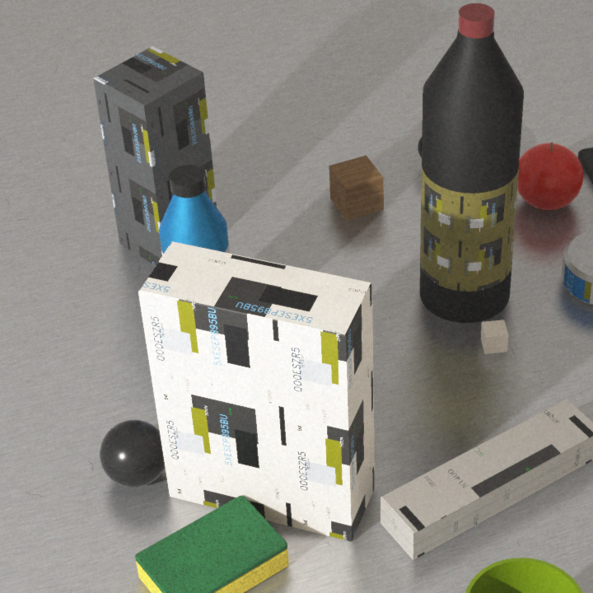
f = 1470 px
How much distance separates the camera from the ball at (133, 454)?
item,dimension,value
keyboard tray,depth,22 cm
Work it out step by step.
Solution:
Physical size ≈ 5.1 cm
Endpoints: (100, 458), (162, 449)
Size in pixels = sqrt((162 - 100)^2 + (458 - 449)^2) = 63 px
Distance = focal length * physical size / size in pixels = 1470 * 5.1 / 63 = 119.0 cm
